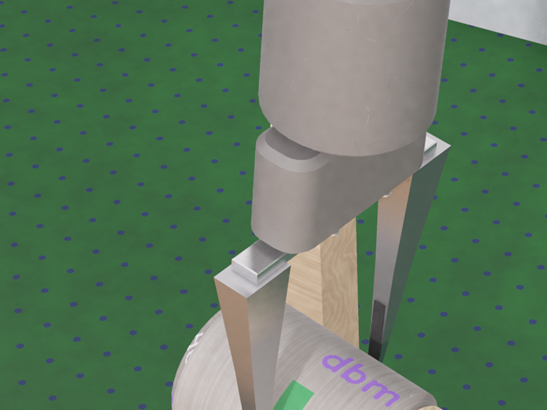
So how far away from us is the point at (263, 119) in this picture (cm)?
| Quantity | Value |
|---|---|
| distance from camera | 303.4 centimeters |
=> 303.4
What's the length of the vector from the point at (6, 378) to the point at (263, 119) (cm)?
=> 62.6
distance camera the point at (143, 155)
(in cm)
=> 297.5
